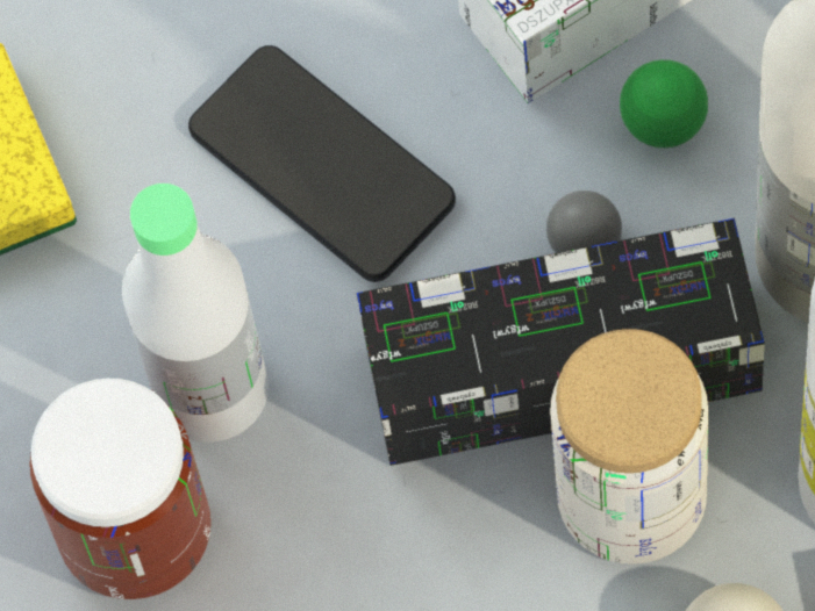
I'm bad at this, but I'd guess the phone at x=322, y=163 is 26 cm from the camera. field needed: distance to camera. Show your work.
True size ~ 14.1 cm
Endpoints: (224, 82), (420, 242)
Apparent size = sqrt((420 - 224)**2 + (242 - 82)**2) = 253 px
Focal length ~ 4310 px
Depth = focal length * true size / apparent size = 4310 * 14.1 / 253 = 240.2 cm
